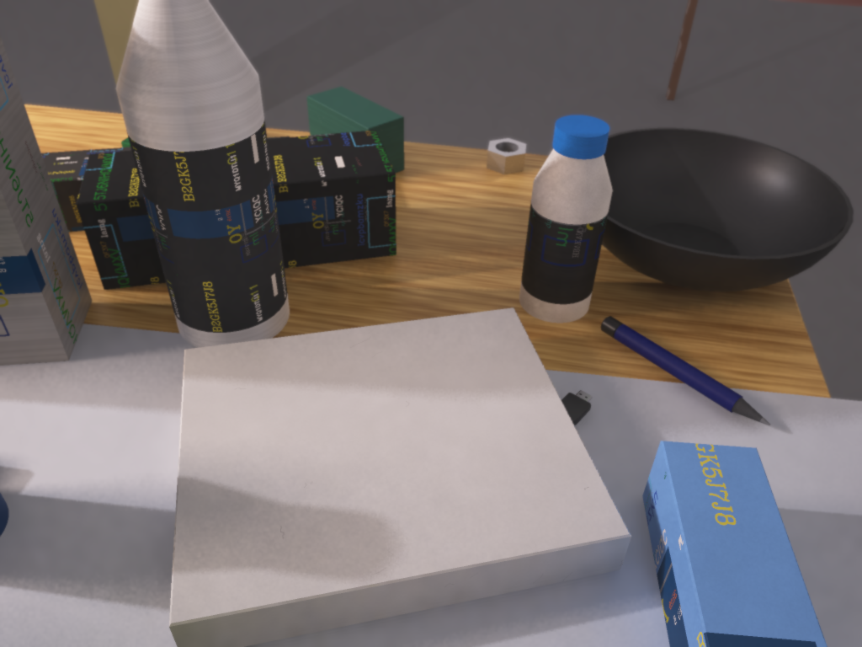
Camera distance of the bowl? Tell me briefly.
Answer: The depth of the bowl is 21.8 inches.
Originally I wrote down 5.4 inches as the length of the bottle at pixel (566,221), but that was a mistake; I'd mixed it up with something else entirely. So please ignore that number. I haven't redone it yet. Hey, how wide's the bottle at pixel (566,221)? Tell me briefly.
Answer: The width of the bottle at pixel (566,221) is 1.8 inches.
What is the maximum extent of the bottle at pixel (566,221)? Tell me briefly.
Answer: The longest visible dimension of the bottle at pixel (566,221) is 5 inches.
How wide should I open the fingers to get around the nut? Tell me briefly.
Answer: For the nut, the width is 1.3 inches.
